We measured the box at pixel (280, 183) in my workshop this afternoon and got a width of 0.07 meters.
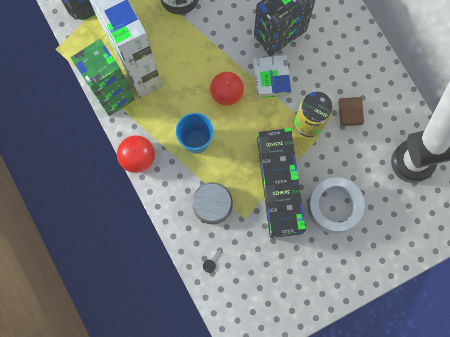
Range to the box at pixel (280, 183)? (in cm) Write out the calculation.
Physical size = 7.0 cm (from the question)
Endpoints: (263, 185), (298, 180)
Apparent size = √((298 - 263)² + (185 - 180)²) = 35 px
Focal length ≈ 690 px
Distance = focal length · physical size / apparent size = 690 · 7.0 / 35 = 138.0 cm
